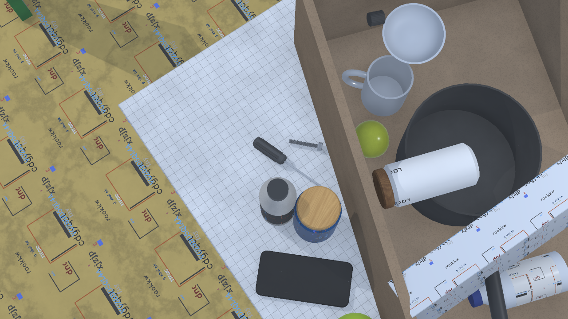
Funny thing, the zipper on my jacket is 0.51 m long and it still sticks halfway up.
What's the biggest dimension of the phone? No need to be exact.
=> 0.14 m
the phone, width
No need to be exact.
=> 0.07 m
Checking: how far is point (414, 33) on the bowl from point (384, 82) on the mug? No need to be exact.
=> 0.1 m
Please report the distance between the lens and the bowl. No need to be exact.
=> 1.19 m
